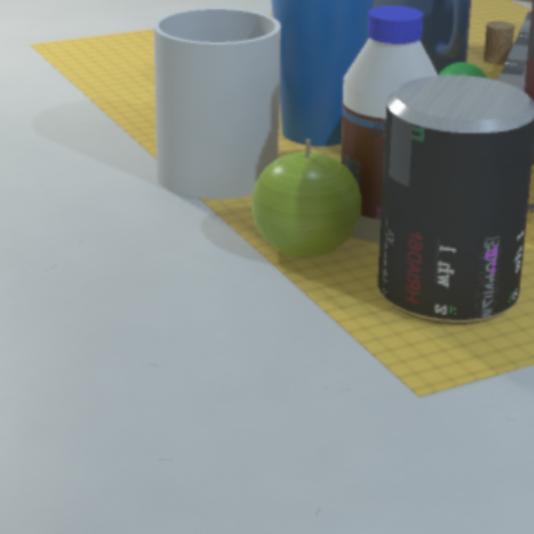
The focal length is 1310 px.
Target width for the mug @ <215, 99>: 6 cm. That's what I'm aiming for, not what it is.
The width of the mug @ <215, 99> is 7 cm.
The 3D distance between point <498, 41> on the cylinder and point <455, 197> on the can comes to 44 cm.
